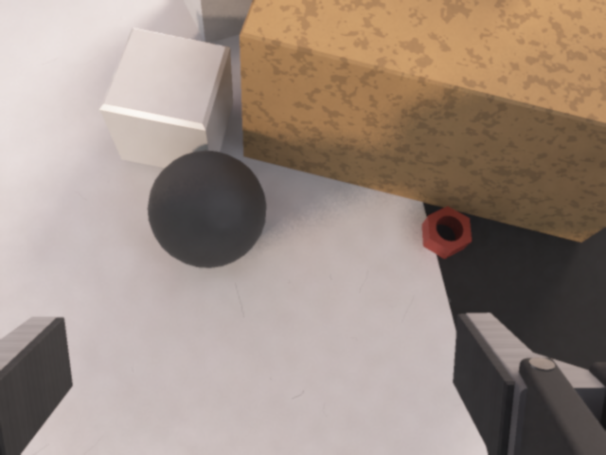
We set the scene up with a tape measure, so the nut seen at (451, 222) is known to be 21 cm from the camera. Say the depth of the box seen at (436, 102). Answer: 16 cm
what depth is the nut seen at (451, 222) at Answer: 21 cm
